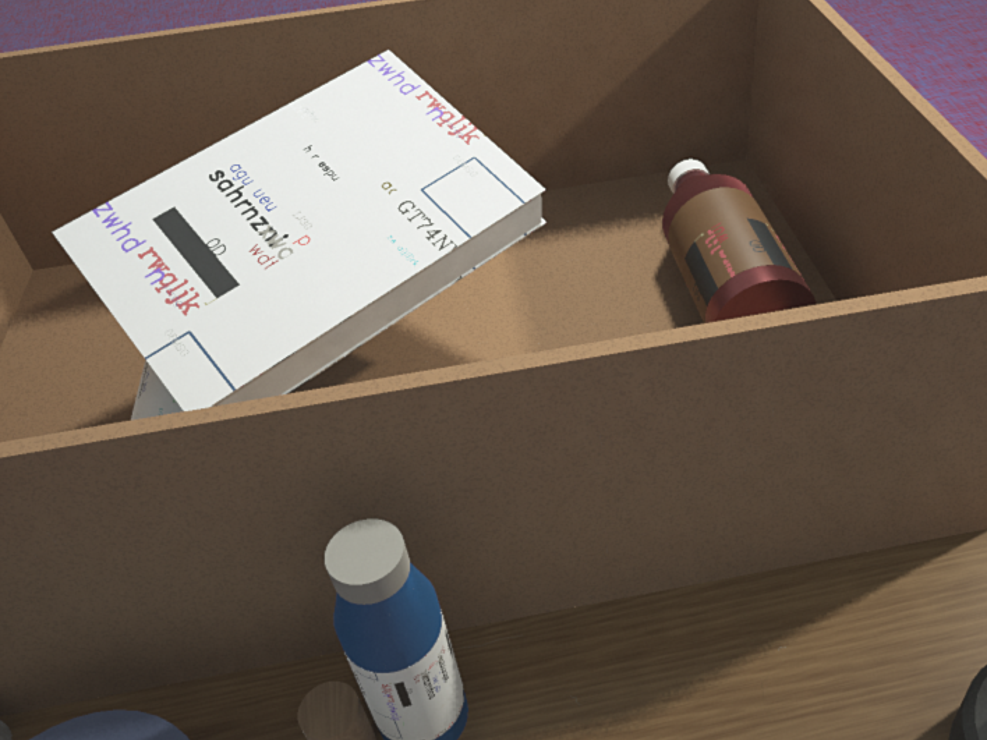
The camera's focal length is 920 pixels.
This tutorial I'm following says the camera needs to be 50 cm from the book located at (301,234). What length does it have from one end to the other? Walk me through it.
Distance ≈ 53.2 cm
Edge pixels: (131, 338), (464, 118)
Size in the image = √((464 - 131)² + (338 - 118)²) = 399 px
Real size = distance · size in the image / focal length = 53.2 · 399 / 920 = 23.1 cm
